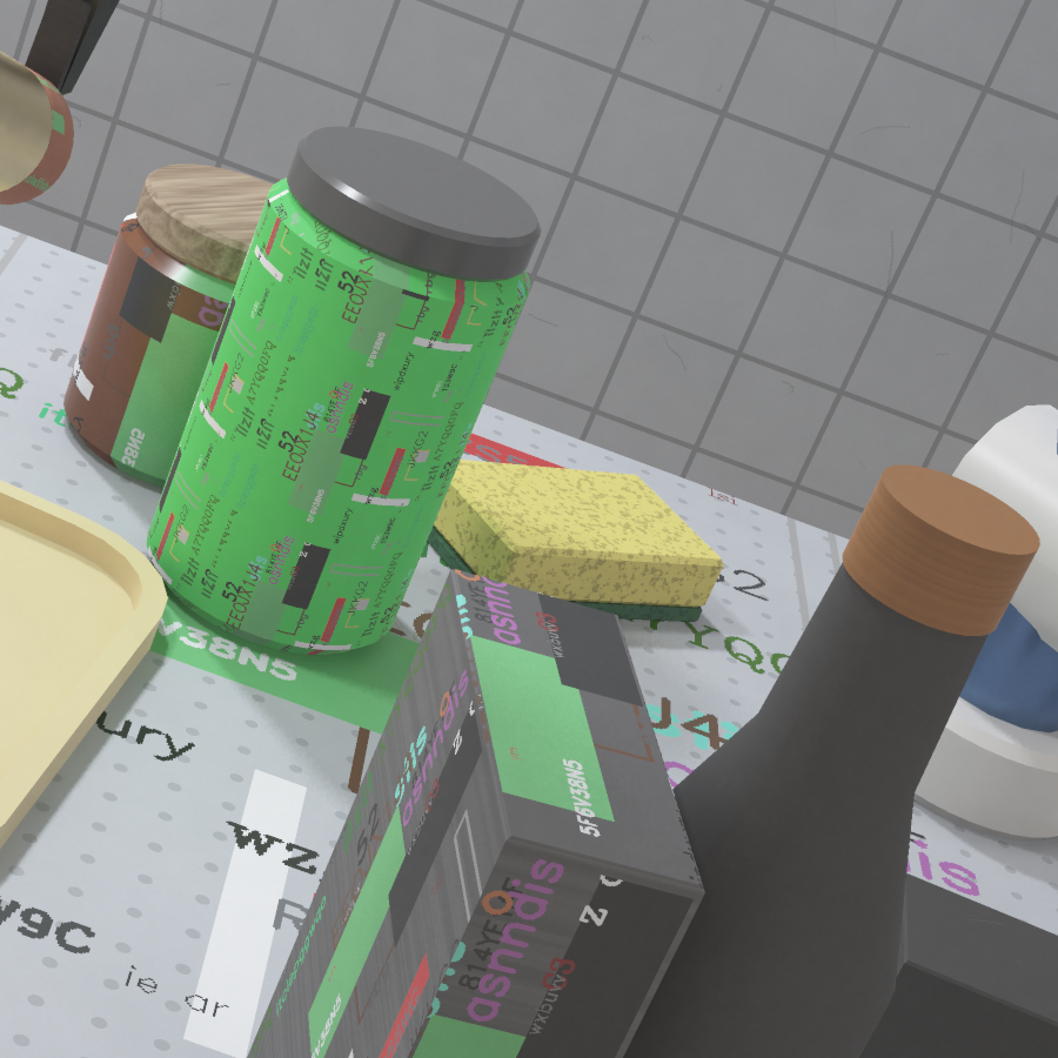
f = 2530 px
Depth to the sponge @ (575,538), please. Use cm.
Approx. 89.6 centimeters.
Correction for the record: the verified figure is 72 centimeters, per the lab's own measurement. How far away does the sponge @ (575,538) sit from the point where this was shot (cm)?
72 centimeters.
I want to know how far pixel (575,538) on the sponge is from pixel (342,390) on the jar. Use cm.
Approx. 13.1 centimeters.
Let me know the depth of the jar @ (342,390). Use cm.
Approx. 61.2 centimeters.
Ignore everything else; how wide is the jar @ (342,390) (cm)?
Approx. 6.7 centimeters.
